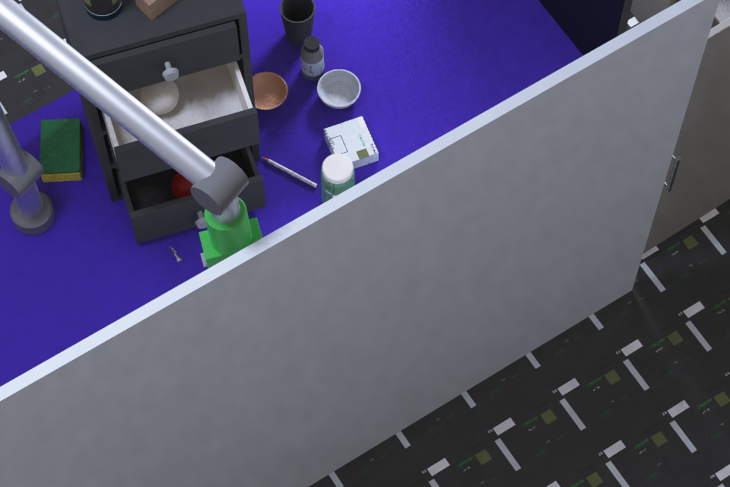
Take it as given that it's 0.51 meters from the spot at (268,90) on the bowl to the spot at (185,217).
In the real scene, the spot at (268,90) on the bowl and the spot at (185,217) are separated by 0.51 meters, point to point.
